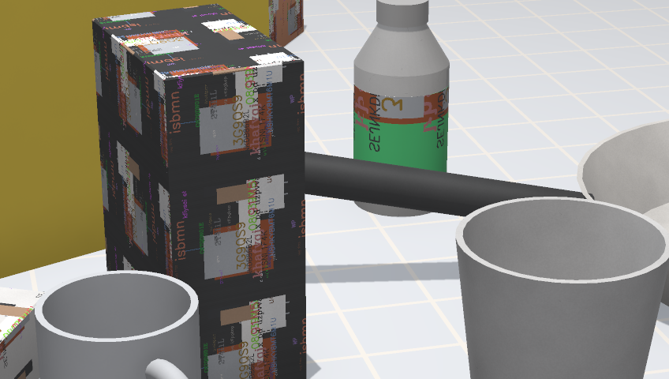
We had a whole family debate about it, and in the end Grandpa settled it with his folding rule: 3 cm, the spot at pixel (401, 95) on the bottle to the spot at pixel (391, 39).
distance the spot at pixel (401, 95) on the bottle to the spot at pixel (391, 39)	3 cm
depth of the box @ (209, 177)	63 cm
